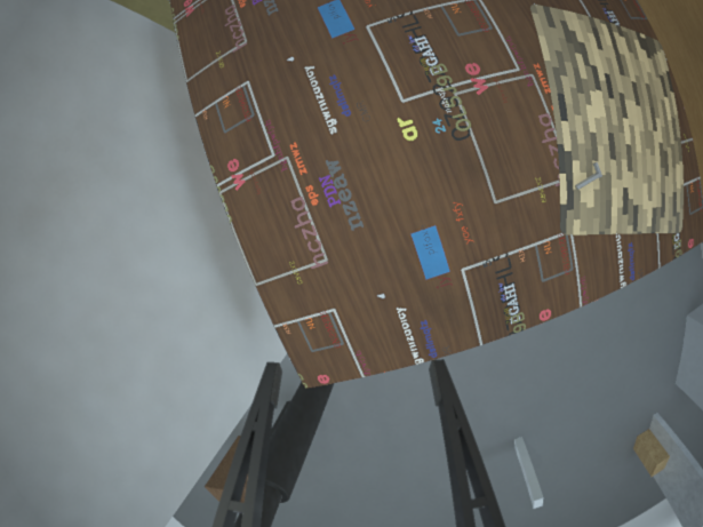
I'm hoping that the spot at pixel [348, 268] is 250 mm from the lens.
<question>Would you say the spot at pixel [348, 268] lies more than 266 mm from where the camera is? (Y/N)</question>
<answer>Y</answer>
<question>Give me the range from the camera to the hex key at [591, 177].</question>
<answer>244 mm</answer>
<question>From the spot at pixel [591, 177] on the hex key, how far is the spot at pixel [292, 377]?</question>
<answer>1544 mm</answer>
